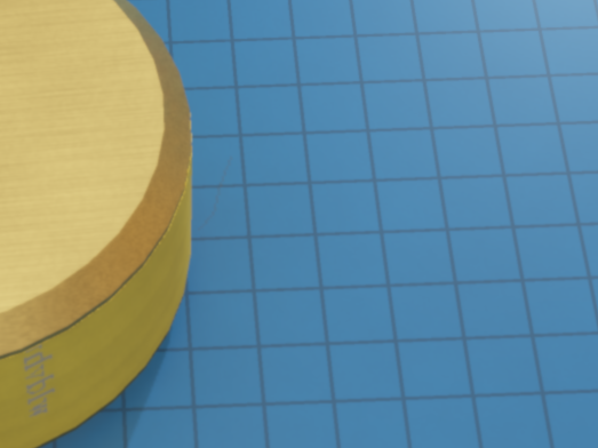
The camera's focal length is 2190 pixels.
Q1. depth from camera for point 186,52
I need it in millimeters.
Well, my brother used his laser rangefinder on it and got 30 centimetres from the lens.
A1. 300 mm

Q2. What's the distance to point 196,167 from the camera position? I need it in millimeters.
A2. 288 mm

